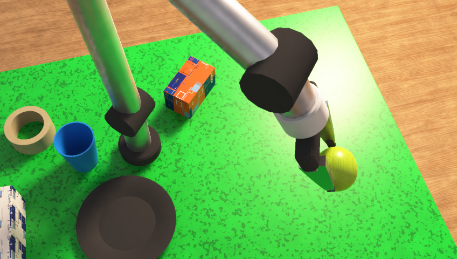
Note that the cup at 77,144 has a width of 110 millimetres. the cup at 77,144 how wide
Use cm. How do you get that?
Physical span ~ 11.0 cm (your figure)
There's nothing to calculate: the width is 11.0 cm.
